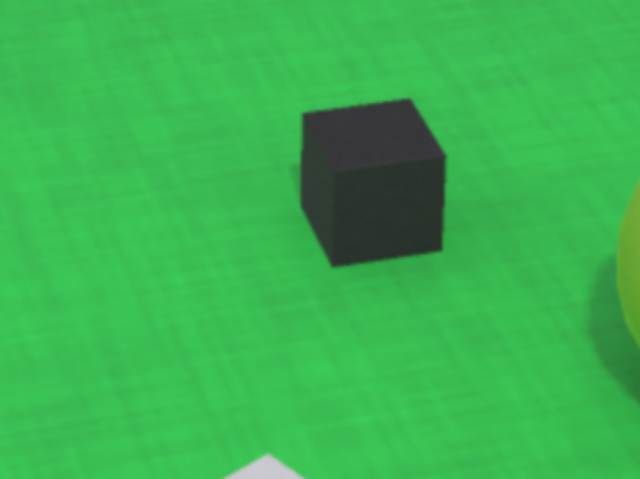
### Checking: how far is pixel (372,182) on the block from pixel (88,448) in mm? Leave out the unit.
103

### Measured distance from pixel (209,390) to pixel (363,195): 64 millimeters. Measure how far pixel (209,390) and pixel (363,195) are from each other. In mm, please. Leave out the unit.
64

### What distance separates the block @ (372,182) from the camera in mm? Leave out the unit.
605

